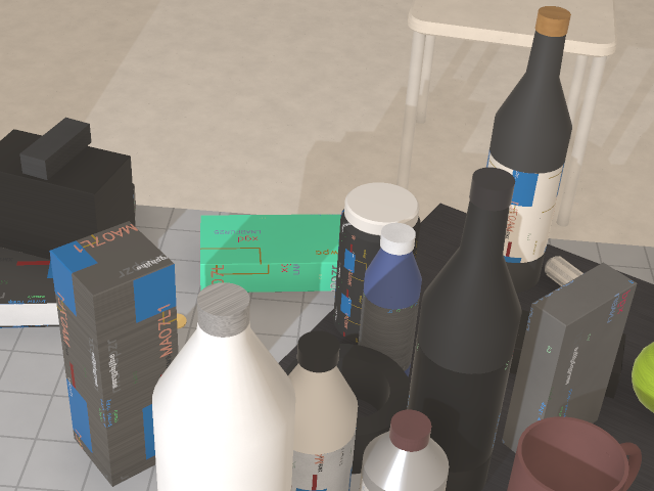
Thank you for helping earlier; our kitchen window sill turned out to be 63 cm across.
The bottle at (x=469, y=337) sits 77.7 cm from the camera.
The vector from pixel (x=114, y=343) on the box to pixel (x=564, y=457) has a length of 37.2 cm.
